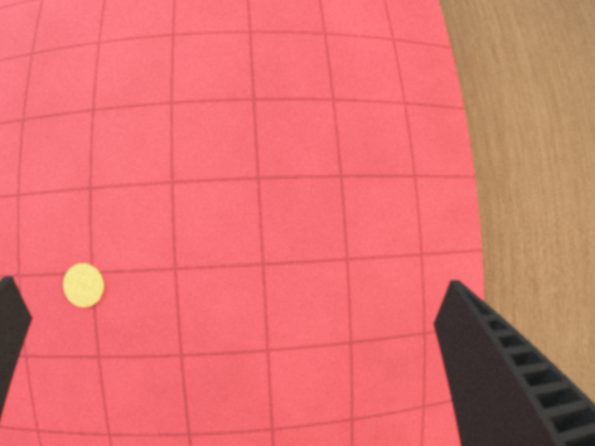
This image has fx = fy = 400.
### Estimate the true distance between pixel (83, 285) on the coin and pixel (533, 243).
Roughly 114.2 centimeters

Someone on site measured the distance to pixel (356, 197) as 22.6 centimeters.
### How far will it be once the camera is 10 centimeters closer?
12.6 centimeters

